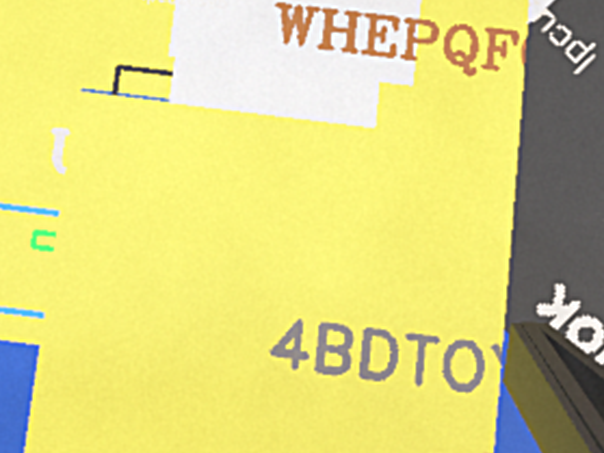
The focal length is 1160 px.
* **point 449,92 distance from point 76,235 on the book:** 7.3 cm
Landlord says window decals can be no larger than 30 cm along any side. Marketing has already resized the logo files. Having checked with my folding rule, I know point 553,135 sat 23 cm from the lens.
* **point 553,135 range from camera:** 23 cm
